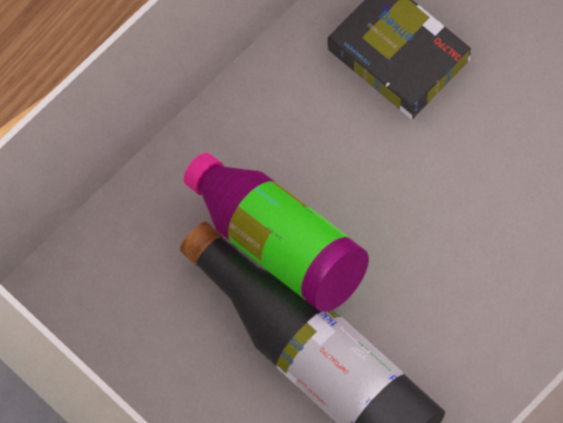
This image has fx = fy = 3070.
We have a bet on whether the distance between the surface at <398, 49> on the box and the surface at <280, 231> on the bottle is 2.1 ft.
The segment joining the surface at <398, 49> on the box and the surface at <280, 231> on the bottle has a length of 0.7 ft.
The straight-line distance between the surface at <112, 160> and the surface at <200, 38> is 0.4 ft.
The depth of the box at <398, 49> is 7.7 ft.
